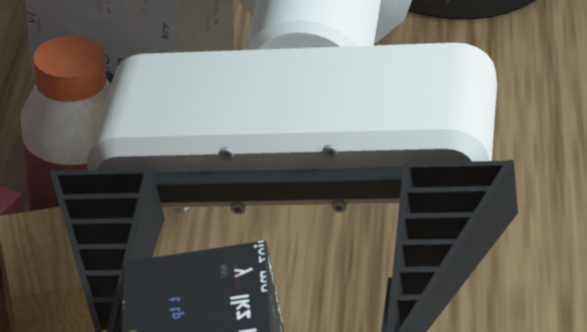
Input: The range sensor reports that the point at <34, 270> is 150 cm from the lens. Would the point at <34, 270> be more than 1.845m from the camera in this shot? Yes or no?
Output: No.
